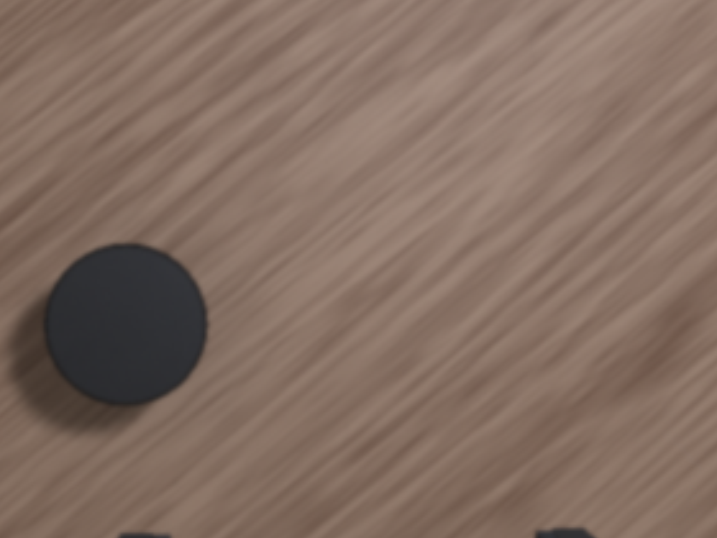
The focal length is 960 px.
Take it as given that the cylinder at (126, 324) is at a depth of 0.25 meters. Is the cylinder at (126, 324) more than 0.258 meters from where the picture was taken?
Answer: no
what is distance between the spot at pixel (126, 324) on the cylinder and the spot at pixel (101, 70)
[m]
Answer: 0.079
